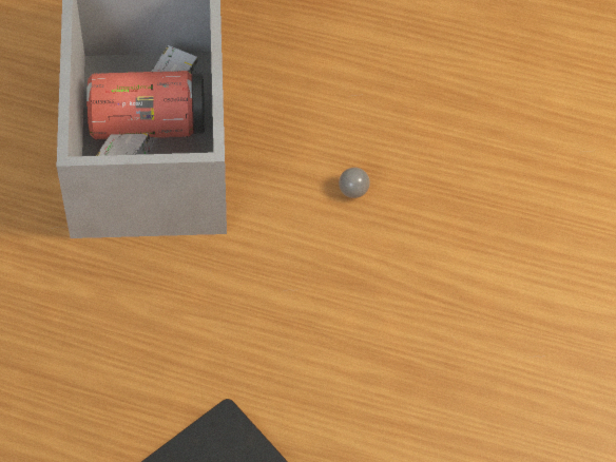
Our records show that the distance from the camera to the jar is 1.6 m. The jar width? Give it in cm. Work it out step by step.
Depth ~ 160.0 cm (from the question)
Opposite edges: (144, 71), (146, 133)
Size in pixels = sqrt((146 - 144)**2 + (133 - 71)**2) = 62 px
Focal length ~ 1630 px
True size = depth * size in pixels / focal length = 160.0 * 62 / 1630 = 6.1 cm
